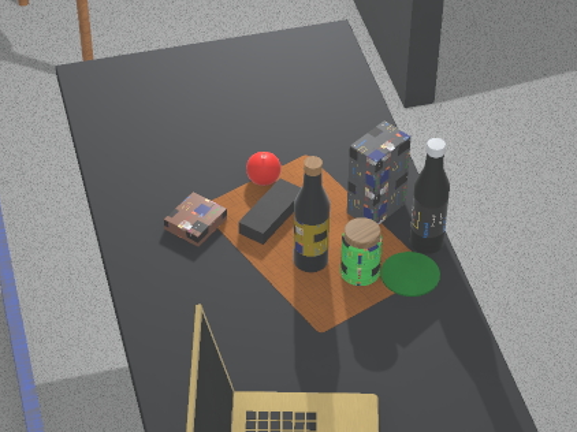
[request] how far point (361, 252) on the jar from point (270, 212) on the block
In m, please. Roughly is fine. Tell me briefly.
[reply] Just about 0.2 m.
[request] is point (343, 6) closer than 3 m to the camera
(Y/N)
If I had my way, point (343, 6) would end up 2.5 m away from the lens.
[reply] N
